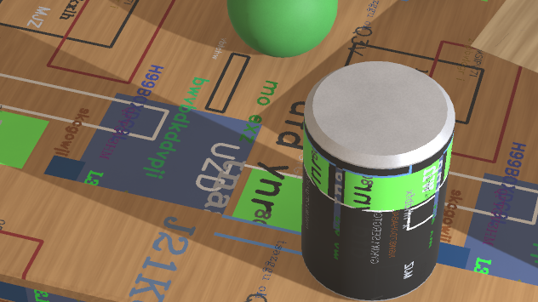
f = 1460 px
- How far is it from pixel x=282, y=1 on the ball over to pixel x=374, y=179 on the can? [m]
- Approx. 0.191 meters
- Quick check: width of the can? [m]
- Approx. 0.072 meters
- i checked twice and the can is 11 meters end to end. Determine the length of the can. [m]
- About 0.126 meters, going by the photo. Is 11 meters a typo?
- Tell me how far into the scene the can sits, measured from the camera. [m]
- Approx. 0.697 meters
